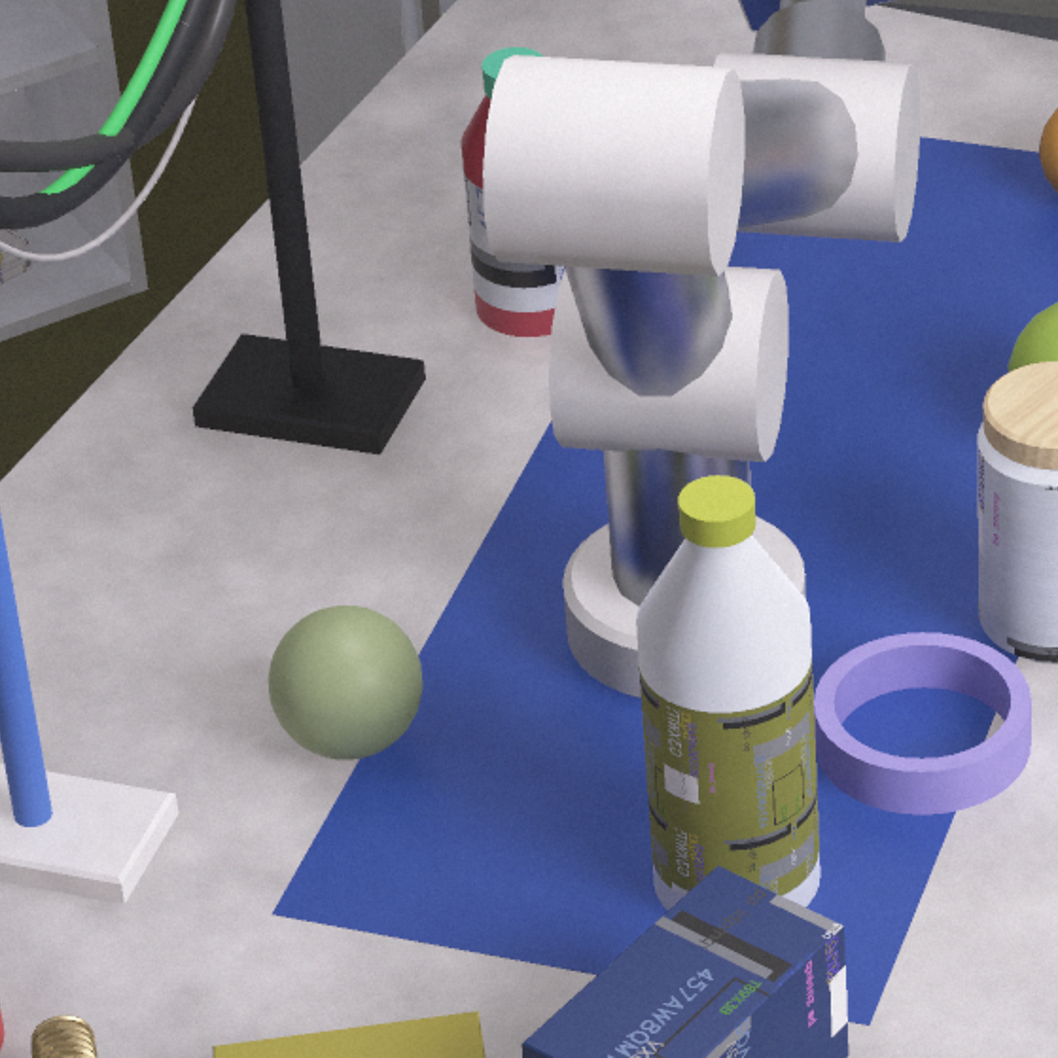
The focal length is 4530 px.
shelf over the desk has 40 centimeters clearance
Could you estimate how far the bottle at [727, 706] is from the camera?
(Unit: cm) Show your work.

Physical size ~ 6.9 cm
Endpoints: (641, 696), (813, 688)
Apparent size = sqrt((813 - 641)**2 + (696 - 688)**2) = 172 px
Distance from the camera = focal length * physical size / apparent size = 4530 * 6.9 / 172 = 181.7 cm
